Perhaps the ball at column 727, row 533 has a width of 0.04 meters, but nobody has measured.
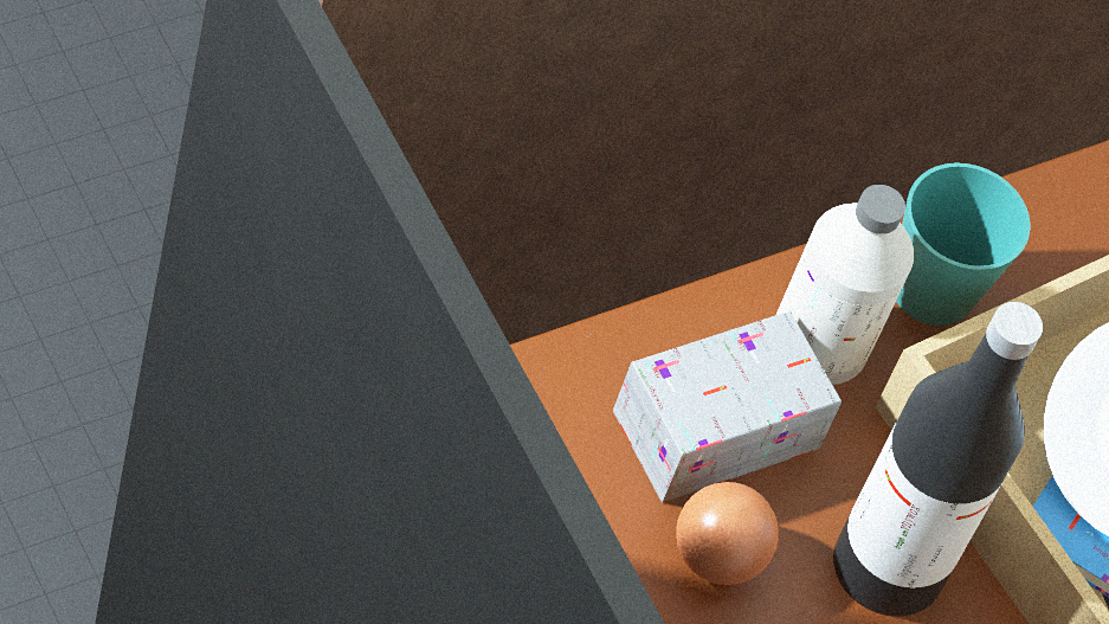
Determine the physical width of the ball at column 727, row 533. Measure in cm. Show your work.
Distance ≈ 238.9 cm
Edge pixels: (677, 533), (778, 533)
Apparent size = 778 - 677 = 101 px
Focal length ≈ 3740 px
True size = distance * apparent size / focal length = 238.9 * 101 / 3740 = 6.5 cm
